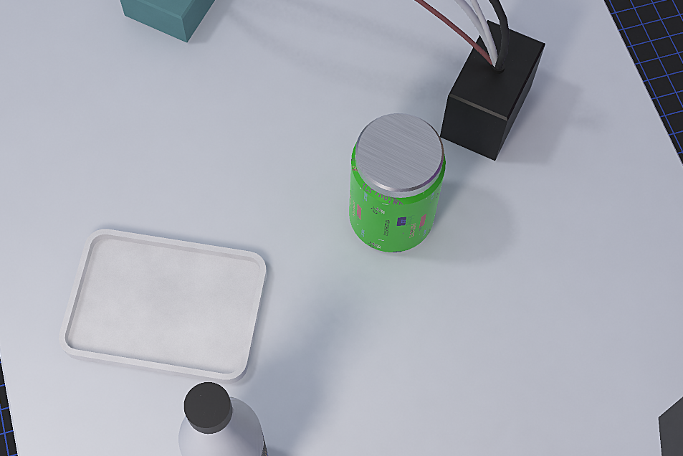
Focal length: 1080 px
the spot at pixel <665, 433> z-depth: 0.827 metres
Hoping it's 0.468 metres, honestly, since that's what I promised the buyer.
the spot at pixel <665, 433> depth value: 0.827 metres
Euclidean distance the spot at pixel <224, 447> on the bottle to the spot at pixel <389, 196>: 0.255 metres
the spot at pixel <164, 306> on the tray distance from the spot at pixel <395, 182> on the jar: 0.245 metres
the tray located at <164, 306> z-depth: 0.96 metres
